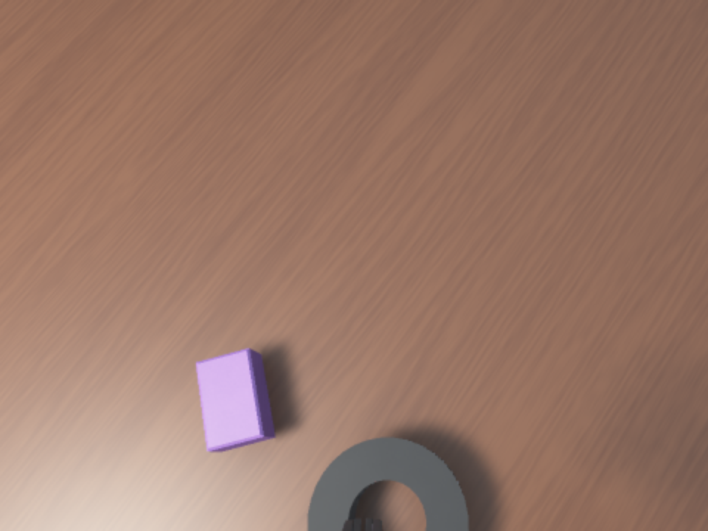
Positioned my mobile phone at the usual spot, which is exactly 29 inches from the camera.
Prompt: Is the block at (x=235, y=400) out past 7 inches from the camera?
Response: yes

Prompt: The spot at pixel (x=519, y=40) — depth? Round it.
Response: 12 inches

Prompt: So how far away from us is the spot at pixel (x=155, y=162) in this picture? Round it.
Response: 13 inches

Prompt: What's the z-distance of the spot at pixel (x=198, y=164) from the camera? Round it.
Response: 13 inches

